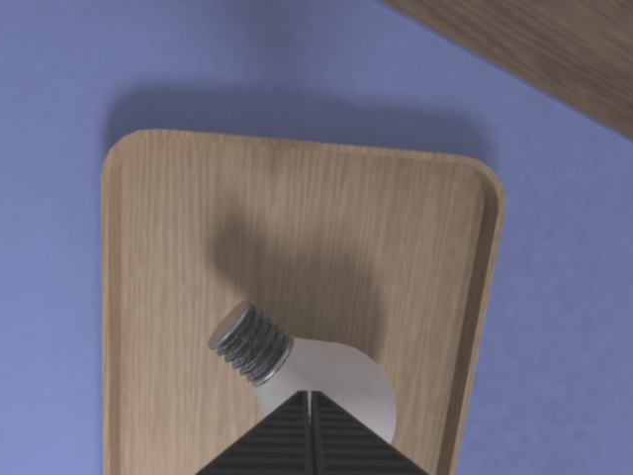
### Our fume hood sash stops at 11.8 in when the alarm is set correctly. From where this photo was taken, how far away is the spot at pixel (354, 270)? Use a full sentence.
The spot at pixel (354, 270) is at a depth of 8.8 in.

